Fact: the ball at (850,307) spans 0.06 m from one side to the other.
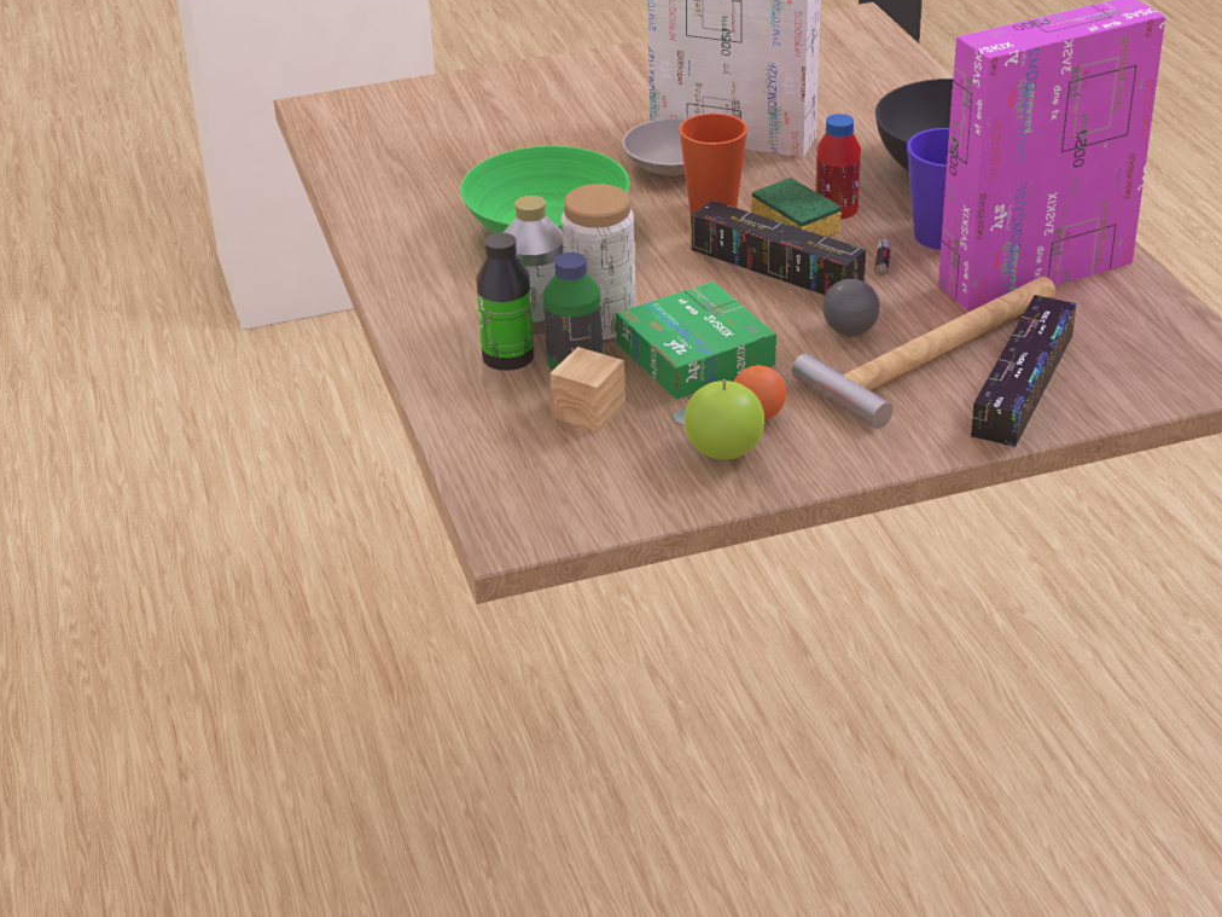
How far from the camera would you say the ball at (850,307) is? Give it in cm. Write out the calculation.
True span = 6.0 cm (given)
Edge pixels: (822, 307), (879, 307)
Span in the image = 879 - 822 = 57 px
Focal length ≈ 1990 px
Distance from the camera = focal length · true span / span in the image = 1990 · 6.0 / 57 = 209.5 cm
